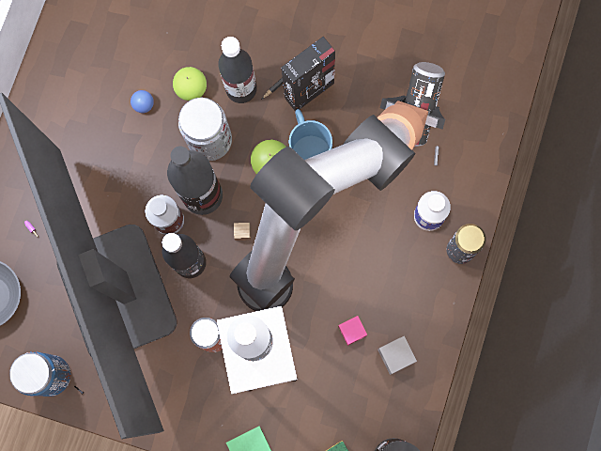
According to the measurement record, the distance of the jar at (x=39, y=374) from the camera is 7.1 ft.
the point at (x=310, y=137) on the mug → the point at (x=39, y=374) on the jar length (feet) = 2.7
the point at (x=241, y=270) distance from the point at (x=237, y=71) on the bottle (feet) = 1.5
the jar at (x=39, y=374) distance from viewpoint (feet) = 7.1
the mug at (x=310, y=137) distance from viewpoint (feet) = 7.9
